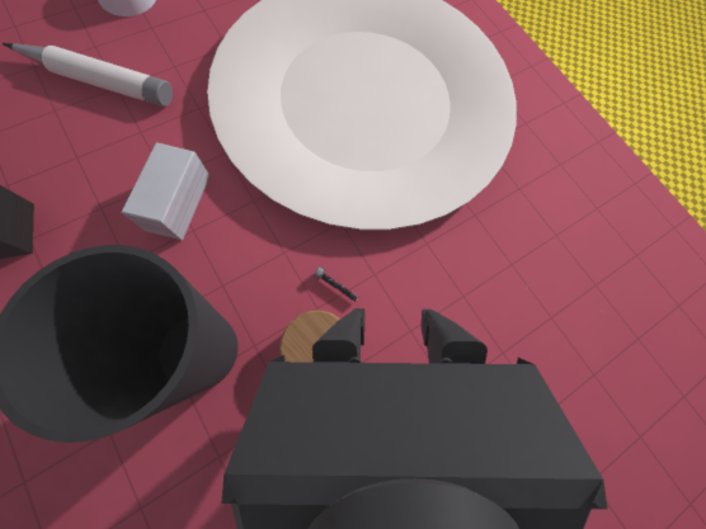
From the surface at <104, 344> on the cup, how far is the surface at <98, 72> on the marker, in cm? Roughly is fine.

20

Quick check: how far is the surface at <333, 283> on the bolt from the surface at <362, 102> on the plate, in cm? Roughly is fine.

15

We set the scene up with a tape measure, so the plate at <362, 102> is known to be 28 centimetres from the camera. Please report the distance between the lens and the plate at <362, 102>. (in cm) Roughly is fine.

28

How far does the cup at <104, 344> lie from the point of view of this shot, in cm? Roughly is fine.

18

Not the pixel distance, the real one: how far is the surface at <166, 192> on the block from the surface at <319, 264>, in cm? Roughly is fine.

10

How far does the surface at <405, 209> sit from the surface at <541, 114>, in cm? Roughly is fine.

16

